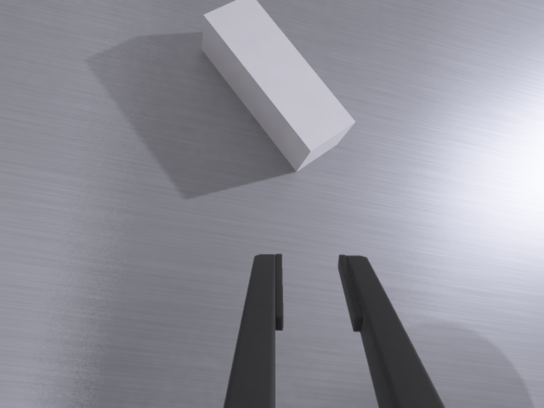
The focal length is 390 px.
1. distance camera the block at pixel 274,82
approx. 20.4 cm
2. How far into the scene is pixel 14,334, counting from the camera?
approx. 17.1 cm
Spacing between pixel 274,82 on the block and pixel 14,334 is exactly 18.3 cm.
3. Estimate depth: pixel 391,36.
approx. 28.7 cm
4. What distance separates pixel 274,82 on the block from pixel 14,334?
18.3 cm
